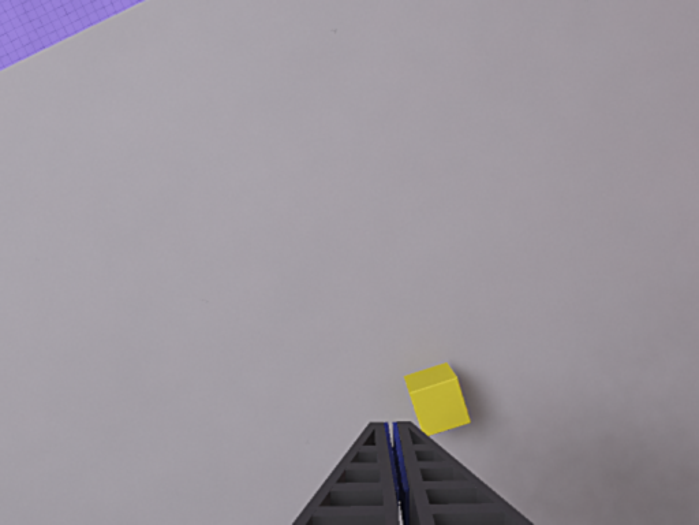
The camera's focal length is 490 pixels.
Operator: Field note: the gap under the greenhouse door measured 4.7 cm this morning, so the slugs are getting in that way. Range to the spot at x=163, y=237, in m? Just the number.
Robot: 0.227
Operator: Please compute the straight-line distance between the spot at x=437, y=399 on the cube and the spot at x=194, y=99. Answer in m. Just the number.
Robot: 0.173
